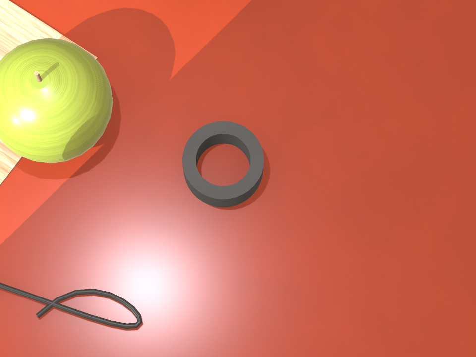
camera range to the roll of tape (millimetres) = 616
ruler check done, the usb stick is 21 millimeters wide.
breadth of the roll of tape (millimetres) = 47
